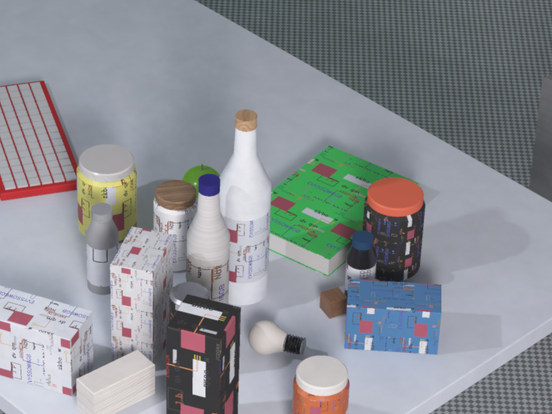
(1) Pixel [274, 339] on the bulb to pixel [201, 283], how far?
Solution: about 0.13 meters
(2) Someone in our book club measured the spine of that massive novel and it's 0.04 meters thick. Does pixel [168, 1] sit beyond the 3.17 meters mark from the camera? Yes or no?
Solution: yes
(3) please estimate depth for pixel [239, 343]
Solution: about 2.76 meters
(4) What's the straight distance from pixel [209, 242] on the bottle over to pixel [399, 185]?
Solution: about 0.32 meters
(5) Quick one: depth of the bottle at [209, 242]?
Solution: about 2.92 meters
